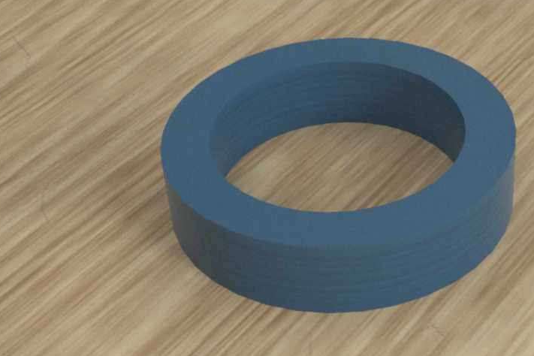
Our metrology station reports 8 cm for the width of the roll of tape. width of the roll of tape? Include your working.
Real span = 8.0 cm (given)
Answer: 8.0 cm
